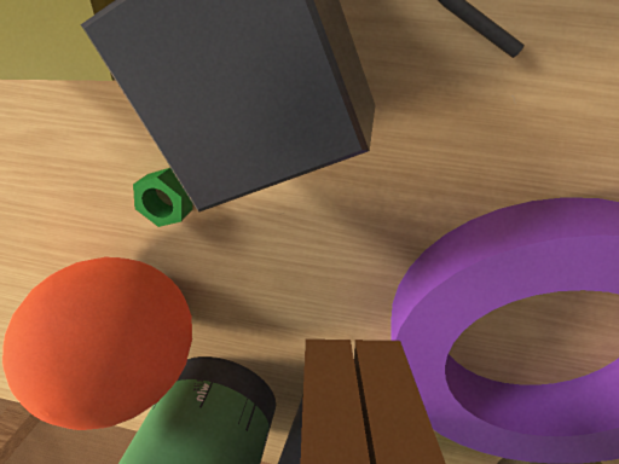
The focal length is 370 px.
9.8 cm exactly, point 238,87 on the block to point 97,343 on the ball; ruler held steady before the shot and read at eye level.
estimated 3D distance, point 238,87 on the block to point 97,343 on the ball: 9.8 cm
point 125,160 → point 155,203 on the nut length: 2 cm
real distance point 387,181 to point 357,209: 1.6 cm
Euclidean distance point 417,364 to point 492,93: 9.8 cm
